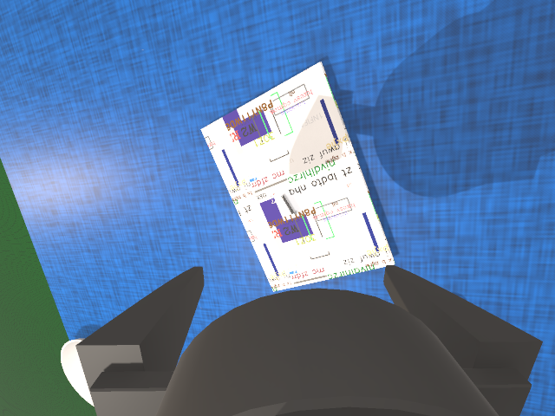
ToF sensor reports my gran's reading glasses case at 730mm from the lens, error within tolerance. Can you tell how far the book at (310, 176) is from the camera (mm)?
219
